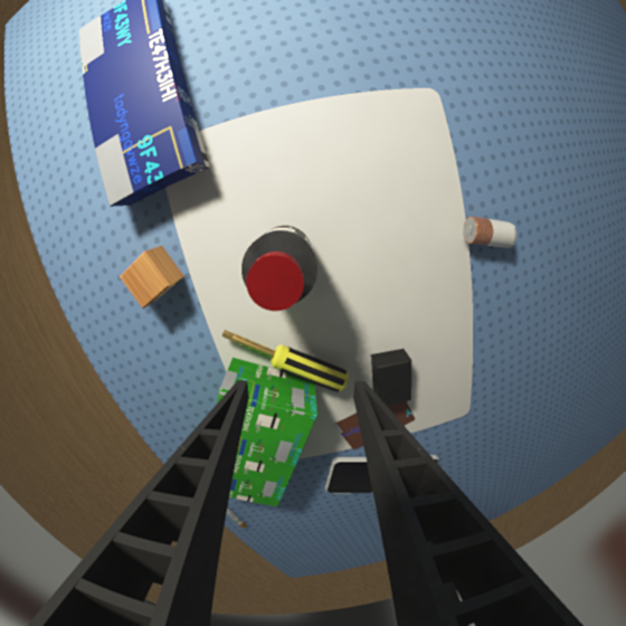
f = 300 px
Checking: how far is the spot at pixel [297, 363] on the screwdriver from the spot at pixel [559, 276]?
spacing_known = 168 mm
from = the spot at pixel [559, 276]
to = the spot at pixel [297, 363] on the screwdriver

168 mm, as you mentioned.

